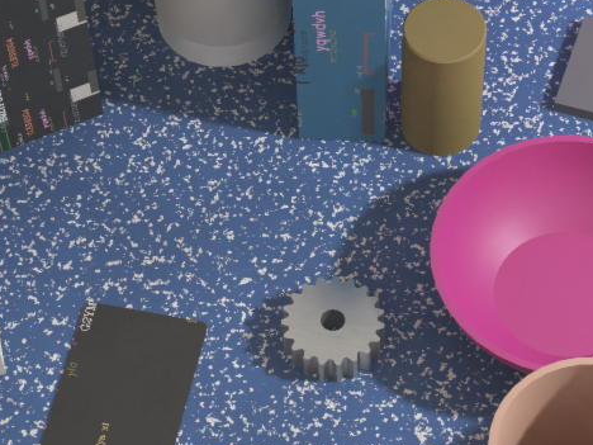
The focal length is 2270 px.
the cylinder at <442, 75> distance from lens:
944 mm
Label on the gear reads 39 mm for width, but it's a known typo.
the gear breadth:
42 mm
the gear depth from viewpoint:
932 mm
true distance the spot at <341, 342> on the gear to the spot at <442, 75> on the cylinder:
119 mm
